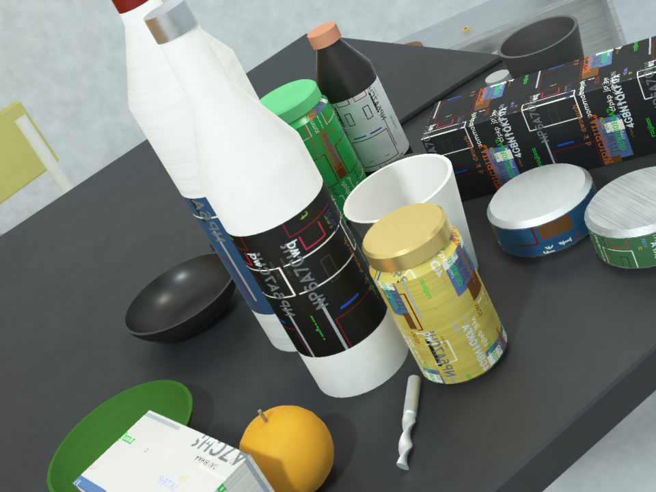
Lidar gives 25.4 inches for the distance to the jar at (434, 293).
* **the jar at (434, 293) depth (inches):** 25.4
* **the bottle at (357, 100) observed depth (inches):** 37.7
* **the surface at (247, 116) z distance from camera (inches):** 25.5
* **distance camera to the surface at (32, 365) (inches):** 40
